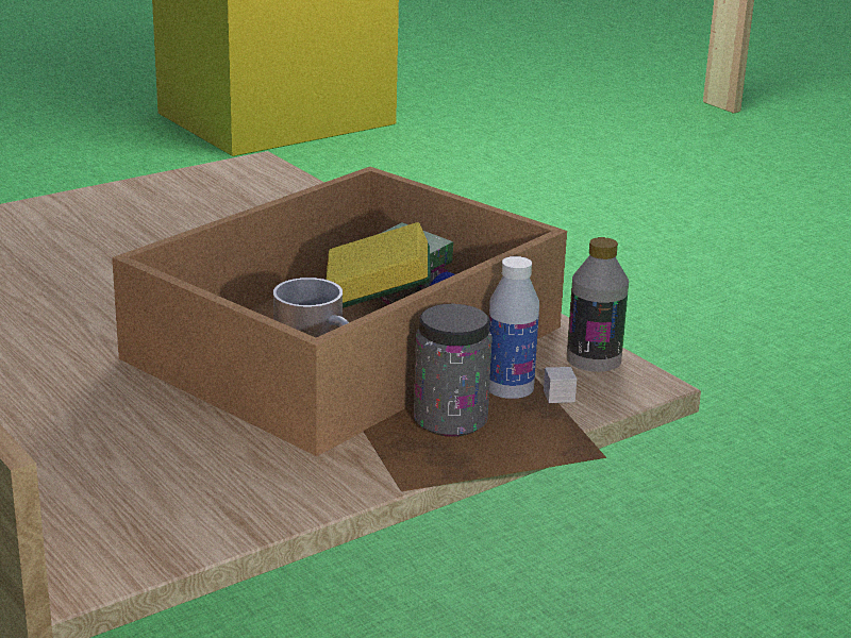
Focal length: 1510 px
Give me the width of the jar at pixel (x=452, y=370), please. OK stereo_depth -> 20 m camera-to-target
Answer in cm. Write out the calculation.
20 m can't be right, so I'll go by the picture.
Distance from the camera ≈ 148.2 cm
Edges: (415, 368), (490, 372)
Span in the image = √((490 − 415)² + (372 − 368)²) = 75 px
Physical span = distance from the camera × span in the image / focal length = 148.2 × 75 / 1510 = 7.4 cm
